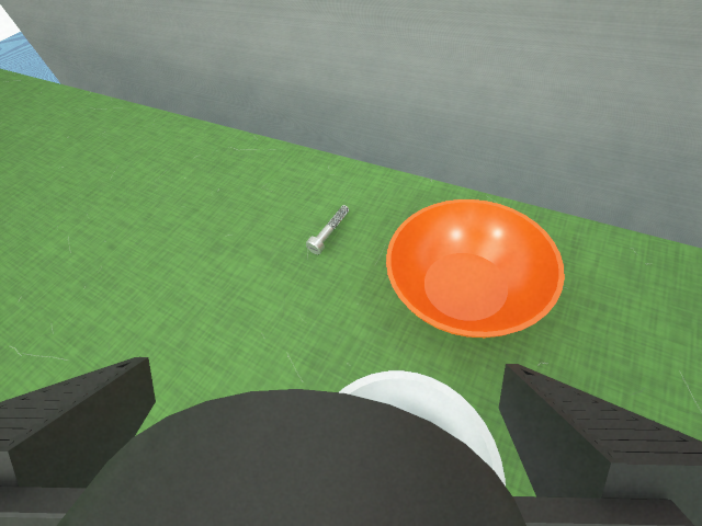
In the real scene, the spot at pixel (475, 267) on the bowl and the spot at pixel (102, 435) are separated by 243 millimeters, point to point.
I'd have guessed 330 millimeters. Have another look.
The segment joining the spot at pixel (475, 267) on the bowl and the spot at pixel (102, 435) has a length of 243 millimeters.
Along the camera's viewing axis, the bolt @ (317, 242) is 296 millimeters out.
